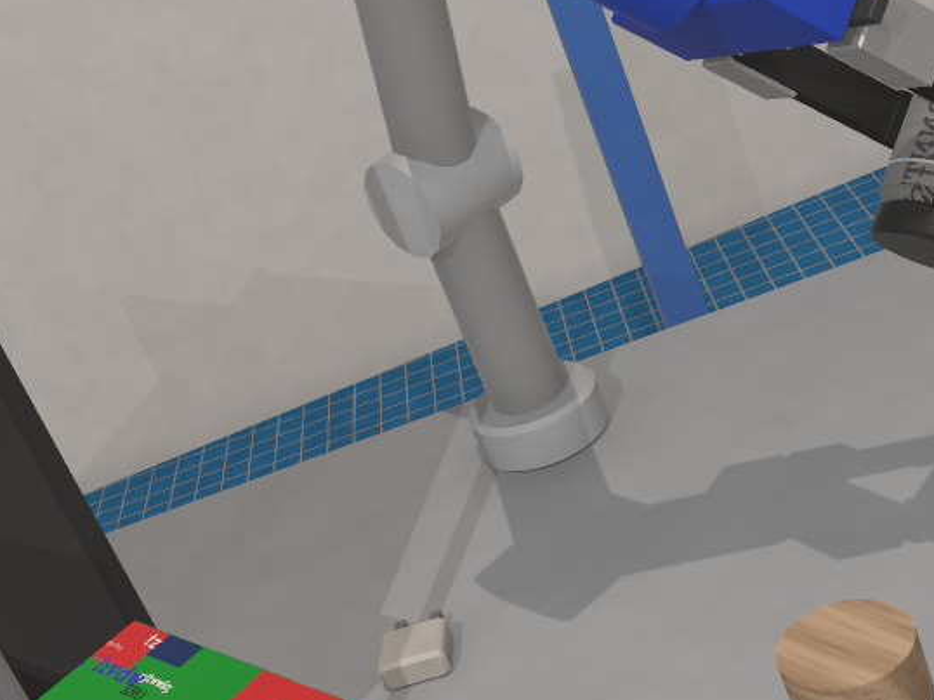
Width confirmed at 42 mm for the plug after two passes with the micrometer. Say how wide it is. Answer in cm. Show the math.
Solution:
Real size = 4.2 cm, as given
So the width is 4.2 cm.
